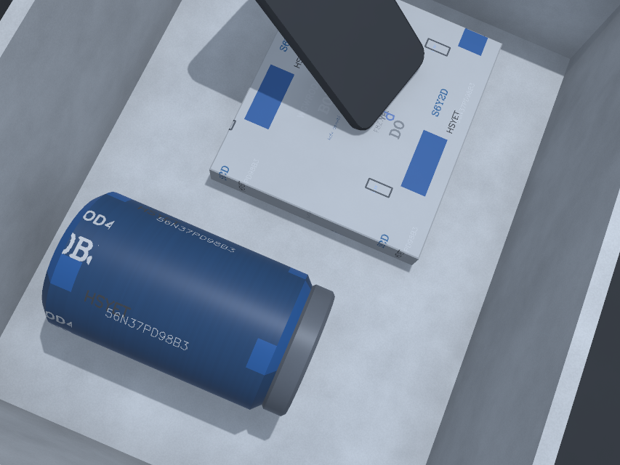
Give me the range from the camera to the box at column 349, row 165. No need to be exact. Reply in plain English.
Maybe 0.47 metres.
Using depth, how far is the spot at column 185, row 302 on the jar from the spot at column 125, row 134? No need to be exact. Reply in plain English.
0.16 metres or so.
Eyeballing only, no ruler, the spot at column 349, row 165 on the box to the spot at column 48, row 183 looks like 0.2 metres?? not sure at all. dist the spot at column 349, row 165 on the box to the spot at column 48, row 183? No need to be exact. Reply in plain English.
I get 0.19 metres.
